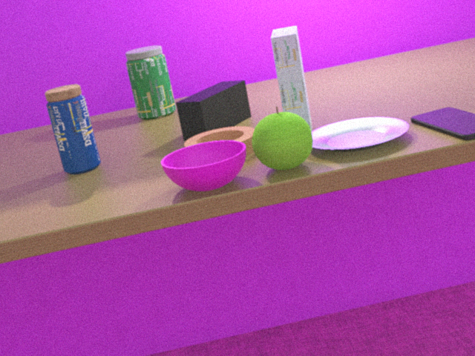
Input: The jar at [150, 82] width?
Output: 3 inches
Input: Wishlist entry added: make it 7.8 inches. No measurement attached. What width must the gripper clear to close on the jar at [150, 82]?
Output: Somewhere near 3 inches.
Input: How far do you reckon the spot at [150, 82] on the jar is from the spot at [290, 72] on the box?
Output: About 17 inches, straight-line.
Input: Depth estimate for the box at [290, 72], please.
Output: The box at [290, 72] sits about 42.9 inches away.
